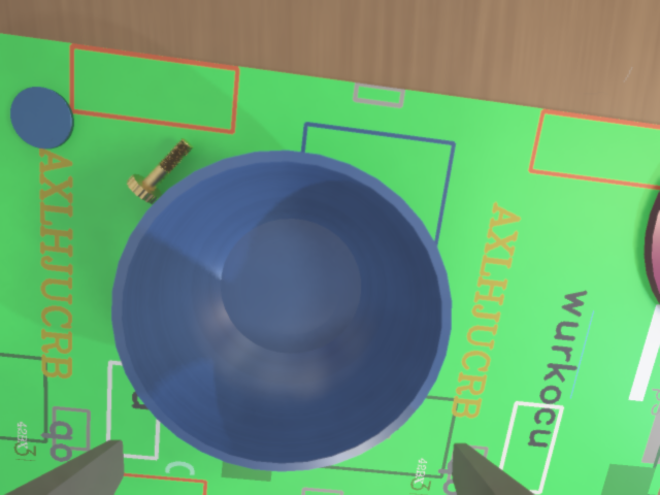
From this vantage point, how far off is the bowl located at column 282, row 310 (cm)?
about 16 cm

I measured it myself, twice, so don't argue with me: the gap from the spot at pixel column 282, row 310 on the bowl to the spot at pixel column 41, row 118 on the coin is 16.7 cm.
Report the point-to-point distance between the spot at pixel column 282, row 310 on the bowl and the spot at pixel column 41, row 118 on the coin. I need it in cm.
16.7 cm

